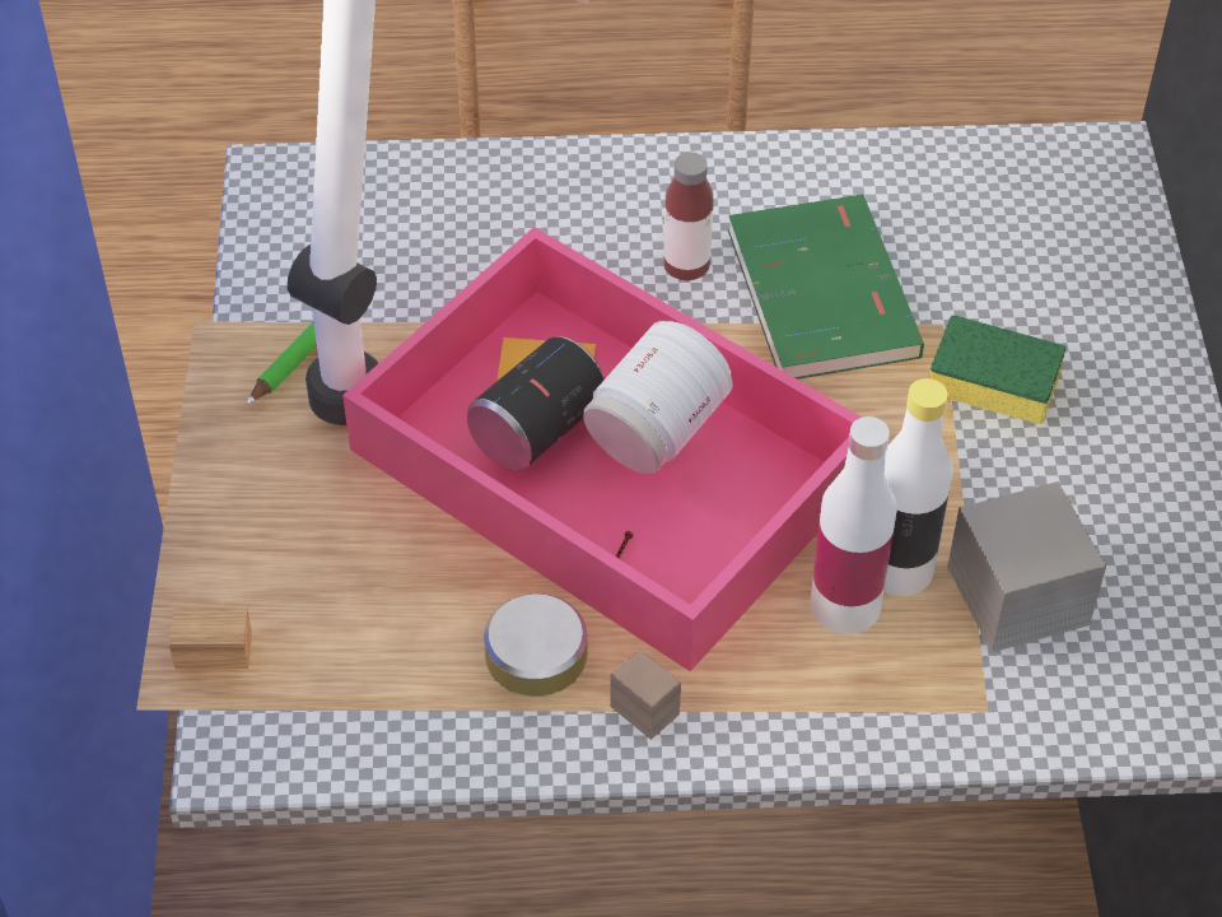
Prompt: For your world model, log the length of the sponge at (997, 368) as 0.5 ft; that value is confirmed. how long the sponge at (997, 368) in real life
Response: 0.5 ft

